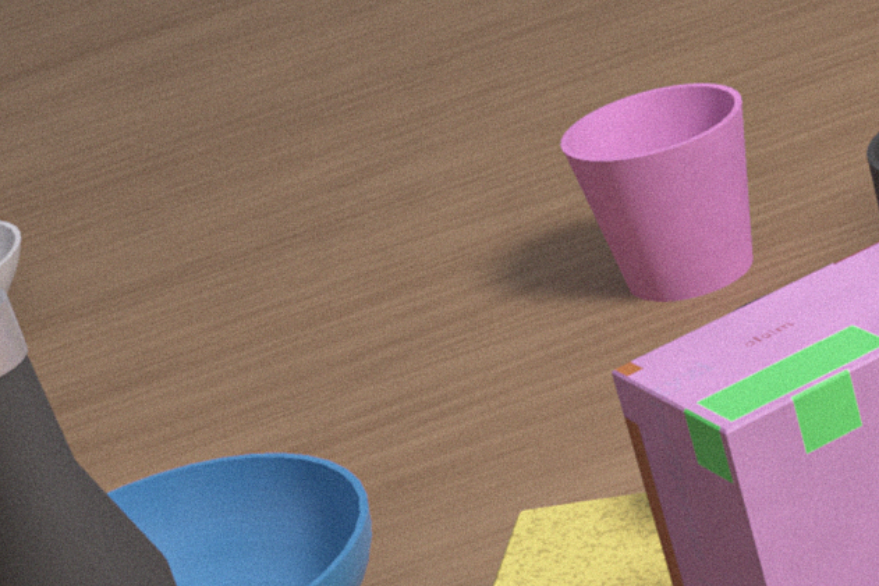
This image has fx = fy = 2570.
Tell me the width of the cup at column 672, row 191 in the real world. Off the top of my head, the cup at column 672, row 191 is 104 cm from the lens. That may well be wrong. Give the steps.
Distance ≈ 114.1 cm
Opposite edges: (591, 210), (745, 179)
Size in the image = √((745 − 591)² + (210 − 179)²) = 157 px
True size = distance × size in the image / focal length = 114.1 × 157 / 2570 = 7.0 cm
